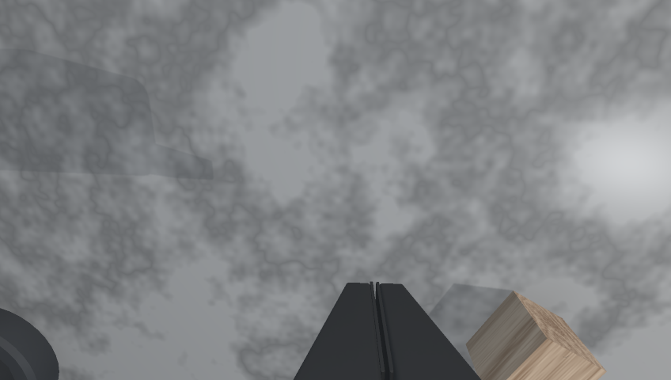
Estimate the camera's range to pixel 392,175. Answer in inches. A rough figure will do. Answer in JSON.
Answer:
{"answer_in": 7}
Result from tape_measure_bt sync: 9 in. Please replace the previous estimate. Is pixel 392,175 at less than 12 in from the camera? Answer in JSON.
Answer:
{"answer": true}
